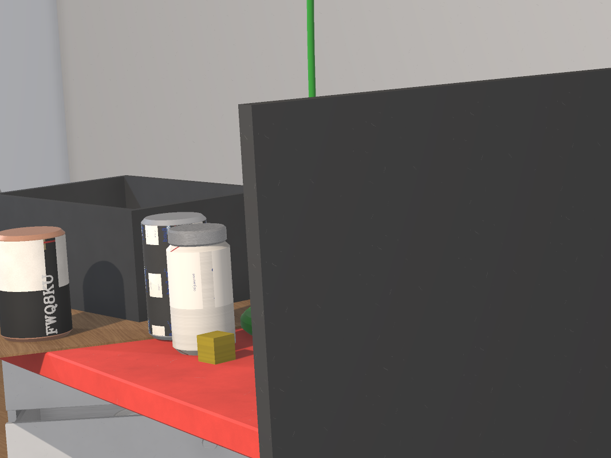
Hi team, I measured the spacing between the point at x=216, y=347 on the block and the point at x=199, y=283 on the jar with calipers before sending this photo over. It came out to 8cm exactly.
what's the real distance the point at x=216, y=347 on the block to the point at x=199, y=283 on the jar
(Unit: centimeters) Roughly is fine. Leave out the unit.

8

